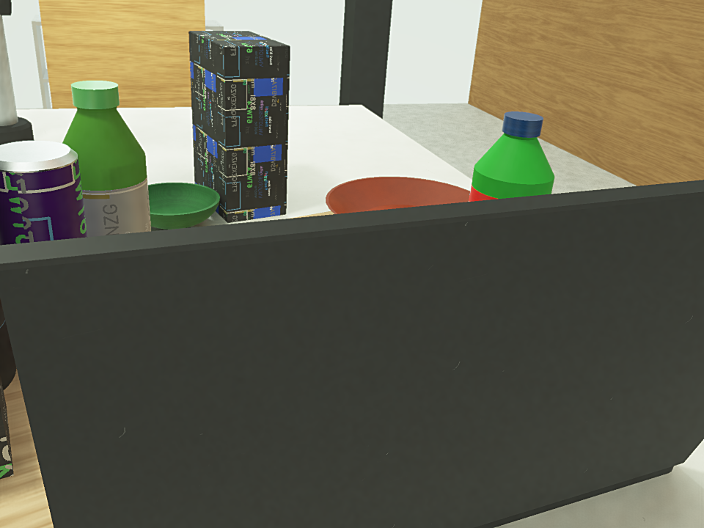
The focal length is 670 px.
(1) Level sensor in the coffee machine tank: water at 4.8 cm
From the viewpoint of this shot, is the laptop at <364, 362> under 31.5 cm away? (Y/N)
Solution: Y
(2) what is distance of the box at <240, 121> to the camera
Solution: around 62.9 cm
